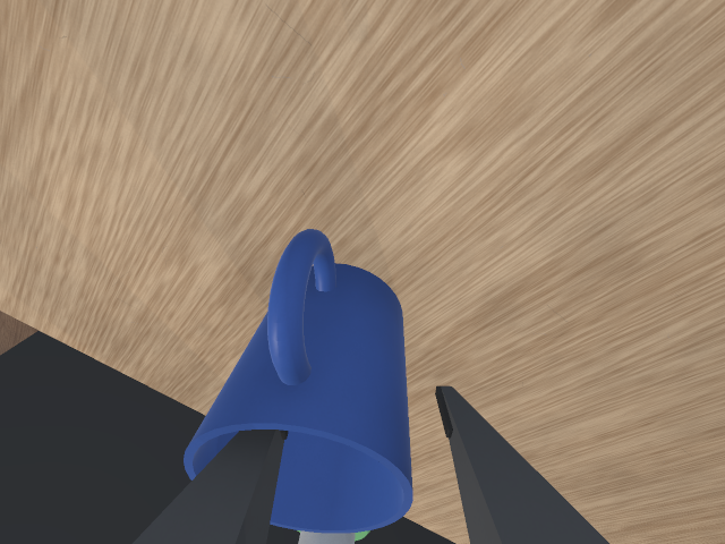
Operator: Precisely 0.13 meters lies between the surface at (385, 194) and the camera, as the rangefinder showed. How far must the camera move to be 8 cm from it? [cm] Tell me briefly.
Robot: Going by the figure you gave, it's 5 cm.
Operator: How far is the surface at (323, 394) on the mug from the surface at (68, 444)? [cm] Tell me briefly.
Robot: 55.2 cm
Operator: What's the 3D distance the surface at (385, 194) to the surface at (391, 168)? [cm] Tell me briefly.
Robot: Straight line: 1.2 cm.
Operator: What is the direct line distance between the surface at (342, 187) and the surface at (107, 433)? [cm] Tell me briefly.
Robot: Straight line: 56.5 cm.
